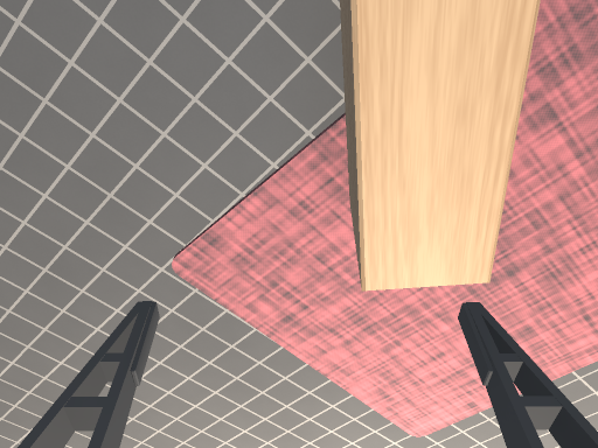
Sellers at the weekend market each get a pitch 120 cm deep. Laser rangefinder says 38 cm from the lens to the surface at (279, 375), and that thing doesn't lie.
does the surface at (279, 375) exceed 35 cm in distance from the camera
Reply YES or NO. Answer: YES.
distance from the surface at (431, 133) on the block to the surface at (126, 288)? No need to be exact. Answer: 24 cm.
